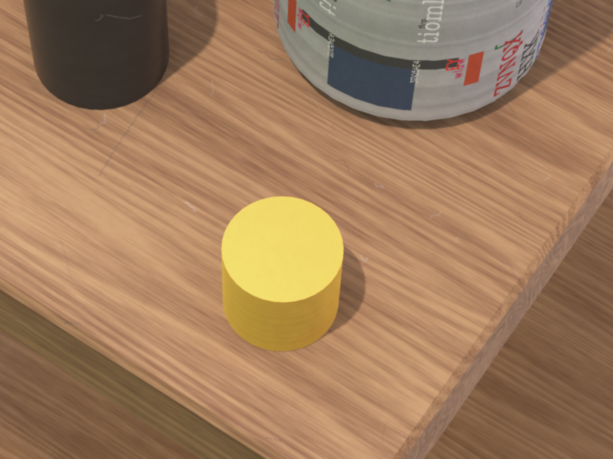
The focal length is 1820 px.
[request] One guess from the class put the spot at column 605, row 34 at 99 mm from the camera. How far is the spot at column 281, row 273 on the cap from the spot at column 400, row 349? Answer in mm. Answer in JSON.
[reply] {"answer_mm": 40}
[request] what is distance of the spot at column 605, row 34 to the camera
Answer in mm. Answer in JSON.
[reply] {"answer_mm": 493}
